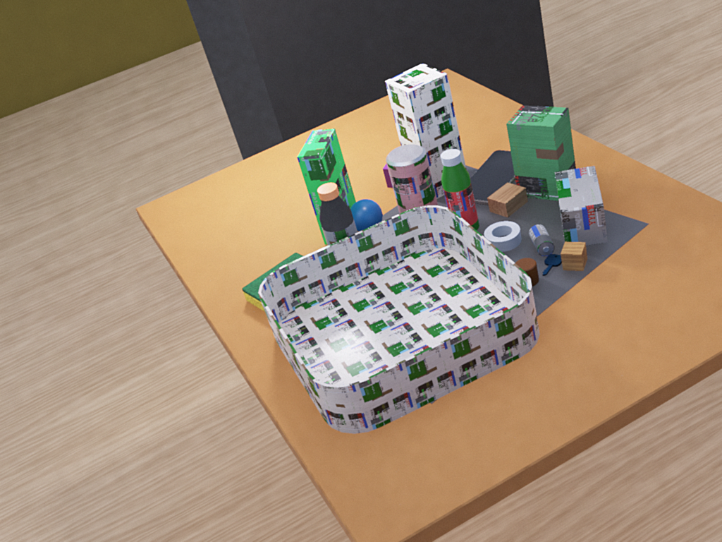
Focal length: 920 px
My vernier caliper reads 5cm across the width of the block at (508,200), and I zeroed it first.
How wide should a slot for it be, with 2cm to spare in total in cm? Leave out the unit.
7
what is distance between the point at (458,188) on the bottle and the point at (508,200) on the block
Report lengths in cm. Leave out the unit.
11
